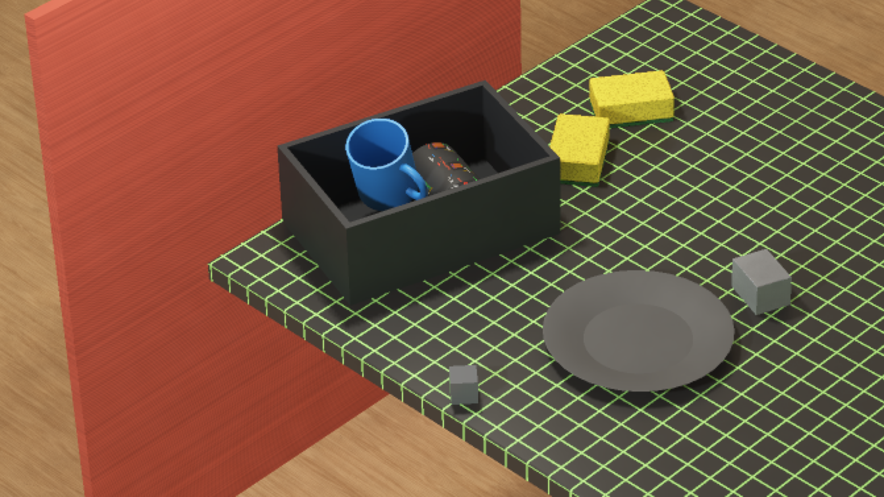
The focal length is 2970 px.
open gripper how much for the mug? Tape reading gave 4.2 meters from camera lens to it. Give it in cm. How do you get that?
Distance ≈ 420.0 cm (given)
Opposite edges: (353, 173), (412, 153)
Size in pixels = √((412 − 353)² + (173 − 153)²) = 62 px
Physical size = distance × size in pixels / focal length = 420.0 × 62 / 2970 = 8.8 cm
